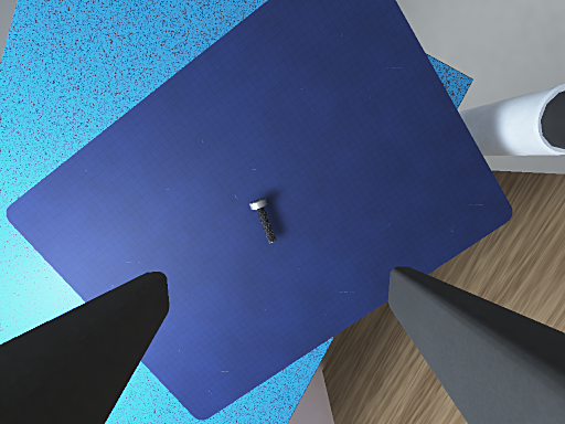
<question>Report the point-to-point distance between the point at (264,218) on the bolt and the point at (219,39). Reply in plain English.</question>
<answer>Straight-line distance, the point at (264,218) on the bolt to the point at (219,39): 23.1 centimeters.</answer>
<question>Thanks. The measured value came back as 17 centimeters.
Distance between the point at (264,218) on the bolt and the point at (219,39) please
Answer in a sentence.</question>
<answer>Between the point at (264,218) on the bolt and the point at (219,39), the distance is 17 centimeters.</answer>
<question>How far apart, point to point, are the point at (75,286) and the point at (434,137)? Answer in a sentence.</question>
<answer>The straight-line distance between the point at (75,286) and the point at (434,137) is 39.9 centimeters.</answer>
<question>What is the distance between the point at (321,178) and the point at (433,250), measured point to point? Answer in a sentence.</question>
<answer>Between the point at (321,178) and the point at (433,250), the distance is 14.4 centimeters.</answer>
